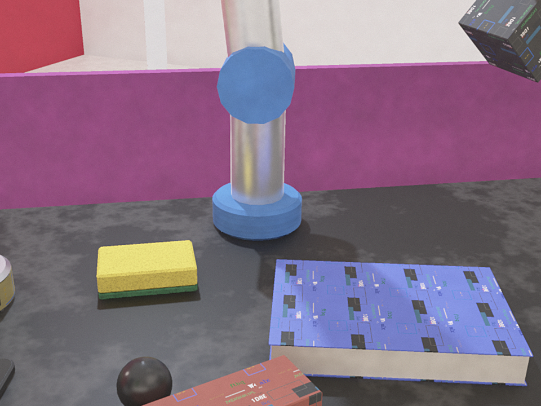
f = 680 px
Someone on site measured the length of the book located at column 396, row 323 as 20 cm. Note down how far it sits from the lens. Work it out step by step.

Real size = 20.0 cm, as given
Opposite edges: (271, 316), (518, 327)
Size in the image = √((518 − 271)² + (327 − 316)²) = 247 px
Depth = focal length × real size ÷ size in the image = 680 × 20.0 ÷ 247 = 55.1 cm
